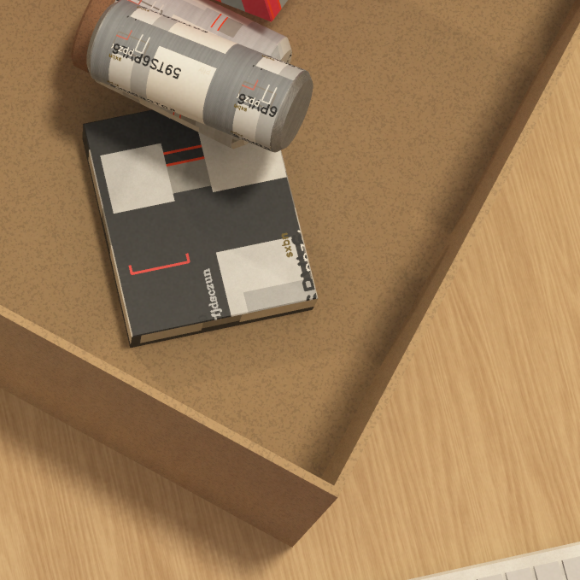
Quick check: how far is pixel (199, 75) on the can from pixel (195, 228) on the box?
14 centimetres
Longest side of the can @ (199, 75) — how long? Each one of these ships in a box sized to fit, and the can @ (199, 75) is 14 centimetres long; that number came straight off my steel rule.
14 centimetres
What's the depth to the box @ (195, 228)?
131 centimetres
